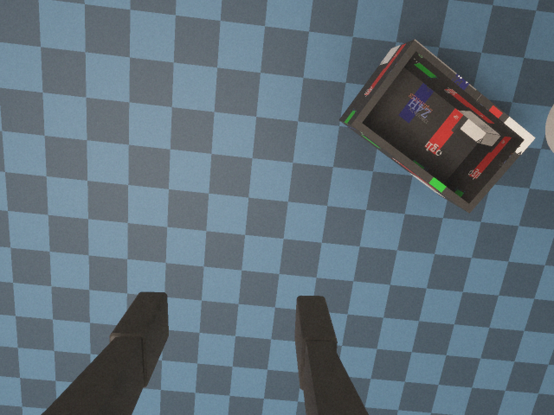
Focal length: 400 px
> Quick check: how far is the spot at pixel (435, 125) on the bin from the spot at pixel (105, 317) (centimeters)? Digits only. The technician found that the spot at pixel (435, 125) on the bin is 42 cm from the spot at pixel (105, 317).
42
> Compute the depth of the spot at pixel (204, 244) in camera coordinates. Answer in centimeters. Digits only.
43.8
